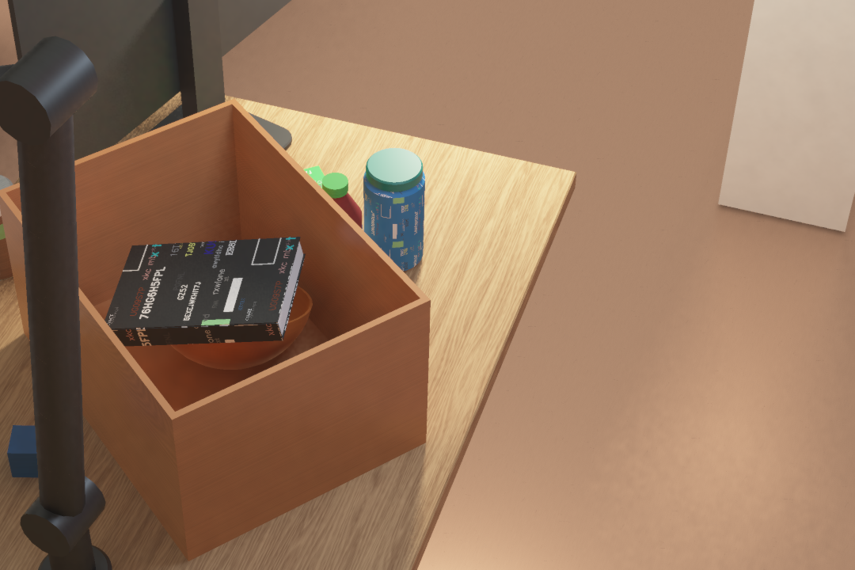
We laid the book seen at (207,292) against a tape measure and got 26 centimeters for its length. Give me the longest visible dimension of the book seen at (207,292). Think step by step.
Physical span: about 26.0 cm (from the question)
No estimate is needed, so the answer is 26.0 cm.
